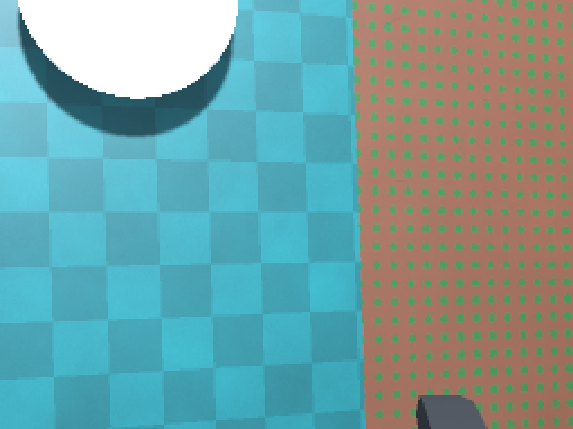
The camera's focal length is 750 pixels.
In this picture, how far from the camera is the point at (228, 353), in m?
approx. 0.331 metres
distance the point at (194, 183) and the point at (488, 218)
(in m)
approx. 0.152 metres
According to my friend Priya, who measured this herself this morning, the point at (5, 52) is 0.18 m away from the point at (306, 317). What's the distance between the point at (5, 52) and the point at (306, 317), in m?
0.18 metres
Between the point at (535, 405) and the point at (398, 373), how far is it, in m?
approx. 0.08 metres
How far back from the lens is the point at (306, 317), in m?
approx. 0.354 metres
